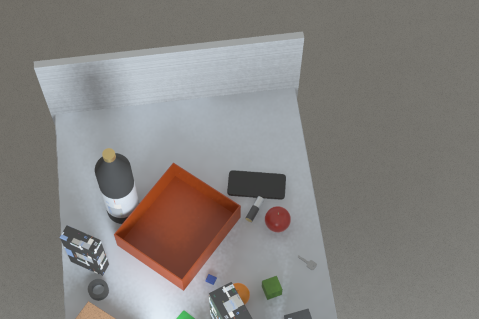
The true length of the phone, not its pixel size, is 0.5 feet.
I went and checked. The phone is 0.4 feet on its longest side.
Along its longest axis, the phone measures 0.4 feet.
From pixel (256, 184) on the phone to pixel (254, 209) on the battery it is 0.2 feet.
